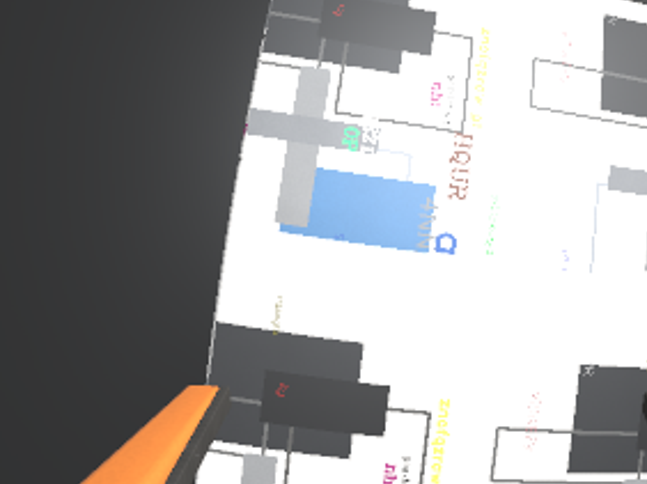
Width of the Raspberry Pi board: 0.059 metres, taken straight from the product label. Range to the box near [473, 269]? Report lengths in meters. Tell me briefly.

The box near [473, 269] is at a depth of 0.213 metres.

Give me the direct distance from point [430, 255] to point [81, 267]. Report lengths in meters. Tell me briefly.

From point [430, 255] to point [81, 267] it is 0.149 metres.

